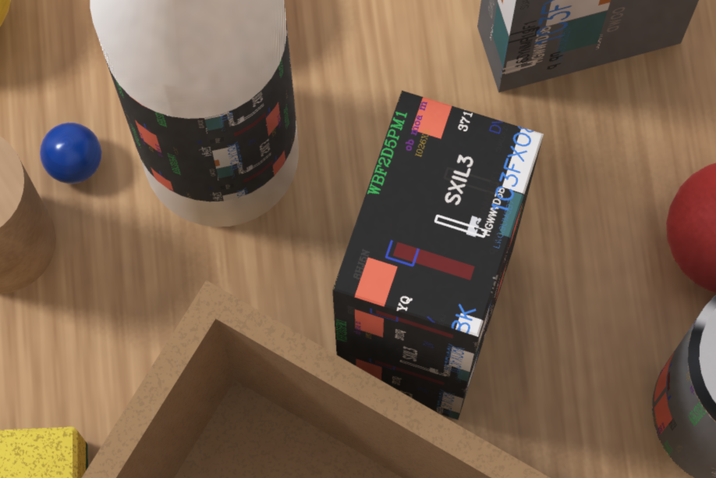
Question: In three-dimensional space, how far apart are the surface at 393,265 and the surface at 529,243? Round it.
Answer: I'd say 19 cm.

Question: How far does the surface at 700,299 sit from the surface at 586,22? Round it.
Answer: Somewhere around 14 cm.

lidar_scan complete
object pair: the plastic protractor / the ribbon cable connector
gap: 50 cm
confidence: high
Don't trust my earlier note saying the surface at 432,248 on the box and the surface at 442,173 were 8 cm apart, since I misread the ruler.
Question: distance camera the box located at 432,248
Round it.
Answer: That's 74 cm.

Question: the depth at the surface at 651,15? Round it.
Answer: I'd estimate 89 cm.

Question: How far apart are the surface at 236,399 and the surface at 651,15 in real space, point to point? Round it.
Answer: It's about 26 cm.

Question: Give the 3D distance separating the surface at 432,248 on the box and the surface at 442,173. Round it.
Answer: approx 3 cm

